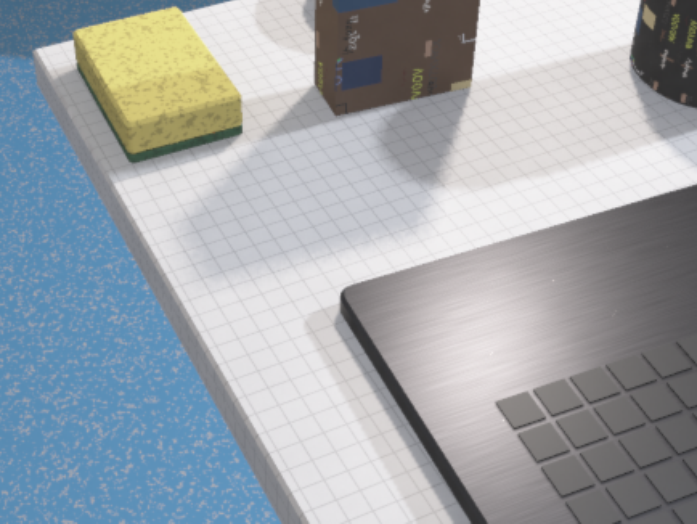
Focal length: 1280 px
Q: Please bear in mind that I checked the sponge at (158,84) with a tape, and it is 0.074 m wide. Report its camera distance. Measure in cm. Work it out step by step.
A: Physical size = 7.4 cm (as stated)
Endpoints: (95, 99), (219, 66)
Apparent size = sqrt((219 - 95)^2 + (99 - 66)^2) = 128 px
Depth = focal length * physical size / apparent size = 1280 * 7.4 / 128 = 74.0 cm
